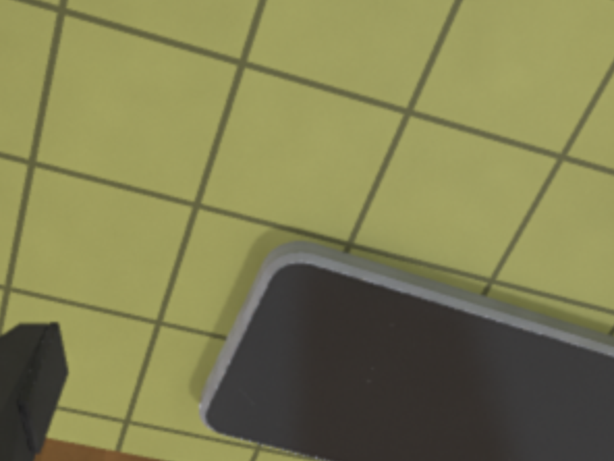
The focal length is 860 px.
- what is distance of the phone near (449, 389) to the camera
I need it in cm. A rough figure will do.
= 25
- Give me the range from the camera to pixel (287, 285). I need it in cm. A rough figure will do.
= 22
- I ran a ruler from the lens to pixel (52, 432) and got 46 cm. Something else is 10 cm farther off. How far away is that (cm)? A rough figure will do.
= 56
